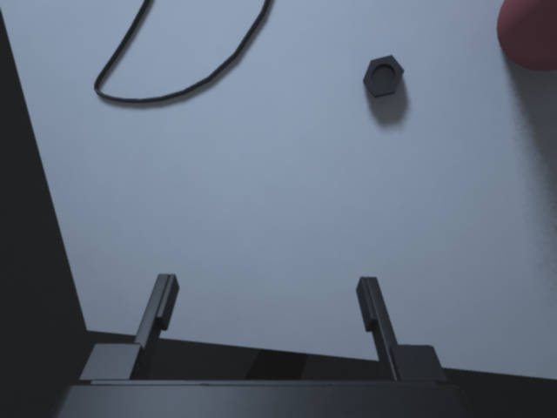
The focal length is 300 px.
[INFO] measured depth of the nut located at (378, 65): 9 inches.
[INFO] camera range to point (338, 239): 11 inches.
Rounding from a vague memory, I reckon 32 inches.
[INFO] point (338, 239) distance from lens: 11 inches.
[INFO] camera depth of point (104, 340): 65 inches.
